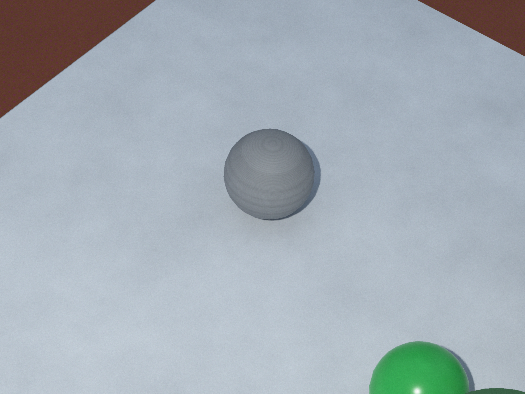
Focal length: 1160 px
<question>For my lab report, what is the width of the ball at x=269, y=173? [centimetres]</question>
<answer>5.1</answer>
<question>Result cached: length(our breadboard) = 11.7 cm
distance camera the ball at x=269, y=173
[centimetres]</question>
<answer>64.3</answer>
